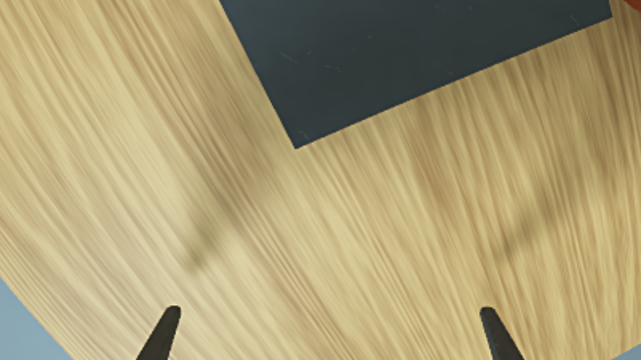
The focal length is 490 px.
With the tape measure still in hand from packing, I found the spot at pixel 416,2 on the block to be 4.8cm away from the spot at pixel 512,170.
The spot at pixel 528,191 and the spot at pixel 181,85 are 7.9cm apart.
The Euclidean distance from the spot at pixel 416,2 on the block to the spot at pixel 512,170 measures 4.8cm.
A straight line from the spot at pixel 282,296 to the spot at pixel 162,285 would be 3cm long.
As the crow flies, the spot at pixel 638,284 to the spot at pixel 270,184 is 10.7cm.
